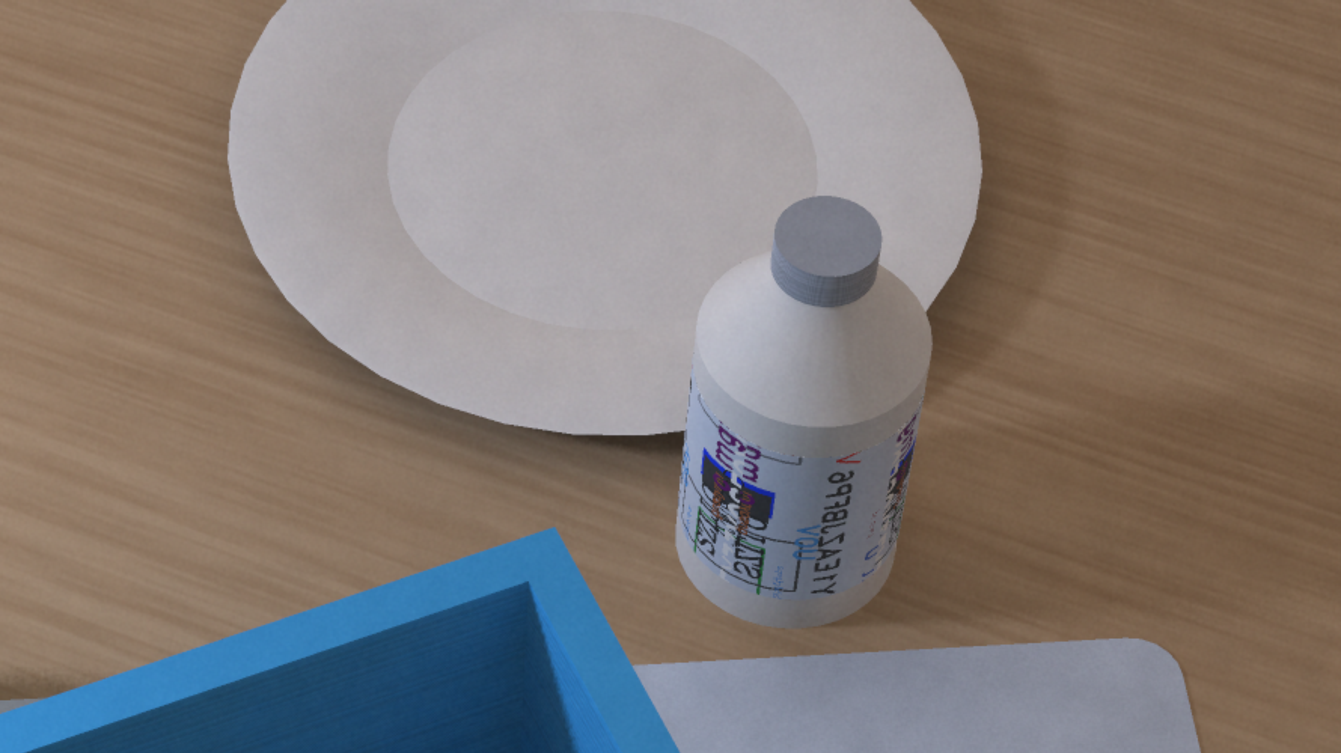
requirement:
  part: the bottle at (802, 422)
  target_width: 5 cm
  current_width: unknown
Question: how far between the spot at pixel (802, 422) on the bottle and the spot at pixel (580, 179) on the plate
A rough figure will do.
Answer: Roughly 21 cm in a straight line.

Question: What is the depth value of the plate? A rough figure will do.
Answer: Close to 125 cm.

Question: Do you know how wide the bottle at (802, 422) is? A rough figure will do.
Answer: That'd be about 7 cm.

